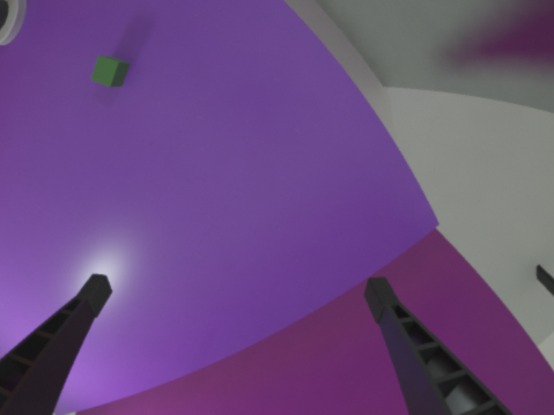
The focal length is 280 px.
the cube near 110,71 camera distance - 23.6 centimetres.
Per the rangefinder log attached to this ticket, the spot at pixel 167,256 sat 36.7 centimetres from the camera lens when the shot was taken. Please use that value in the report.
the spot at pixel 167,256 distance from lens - 36.7 centimetres.
